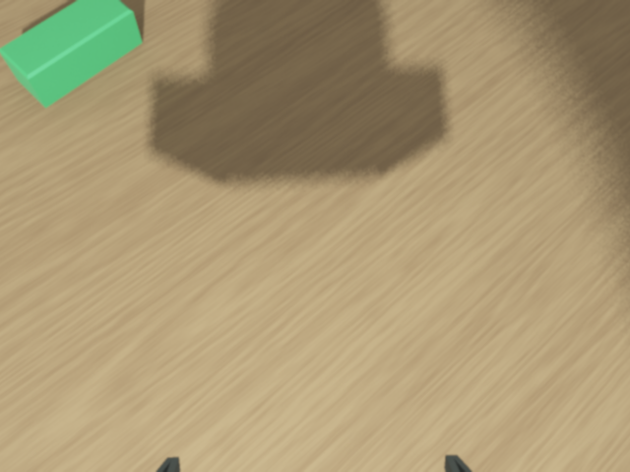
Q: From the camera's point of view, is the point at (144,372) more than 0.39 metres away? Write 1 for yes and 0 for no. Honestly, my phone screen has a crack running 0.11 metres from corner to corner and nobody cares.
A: 0
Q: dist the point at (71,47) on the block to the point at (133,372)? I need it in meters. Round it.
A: They're about 0.19 metres apart.
